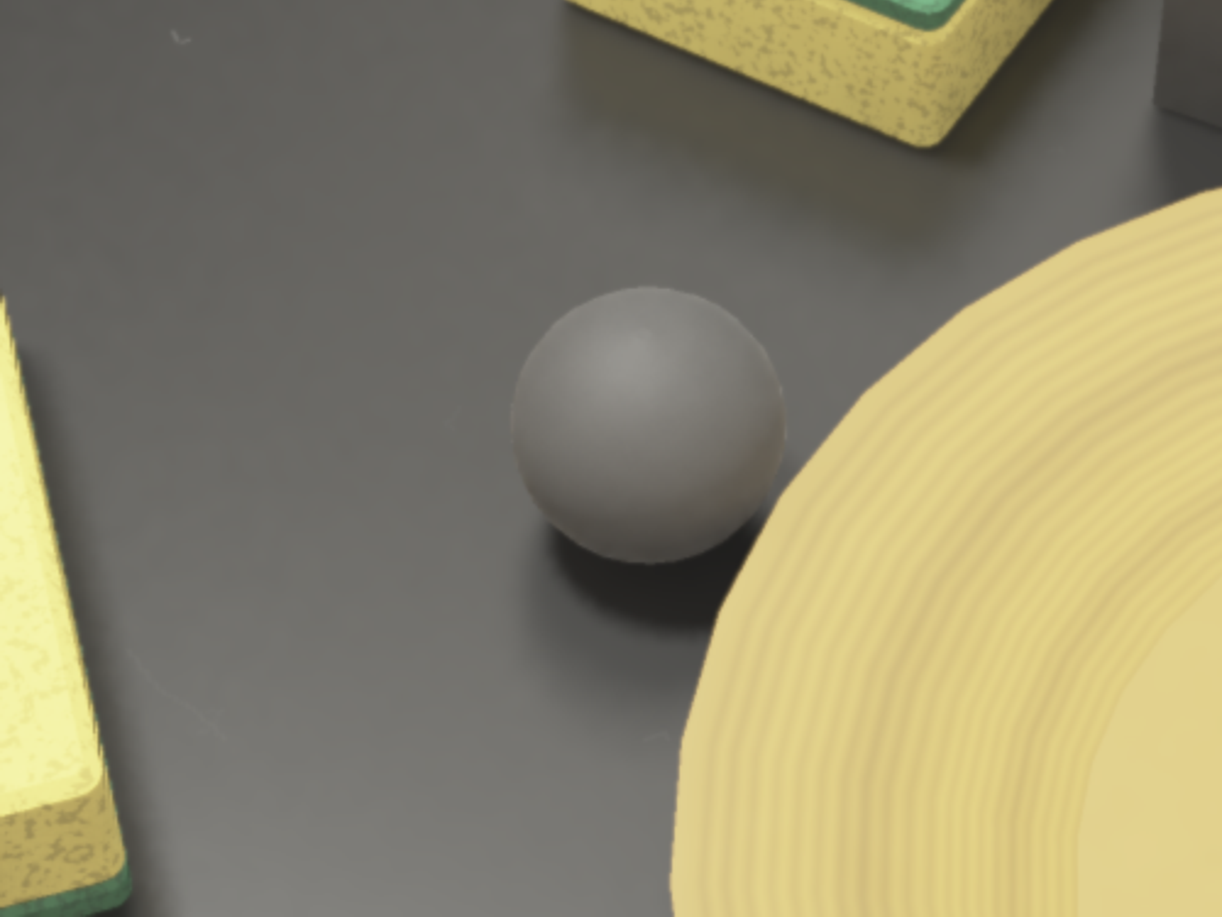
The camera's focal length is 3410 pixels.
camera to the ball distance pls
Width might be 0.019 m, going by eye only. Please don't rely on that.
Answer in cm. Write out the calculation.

Physical size: about 3.9 cm
Edges: (512, 424), (785, 424)
Size in pixels = 785 - 512 = 273 px
Distance from the camera = focal length * physical size / size in pixels = 3410 * 3.9 / 273 = 48.7 cm
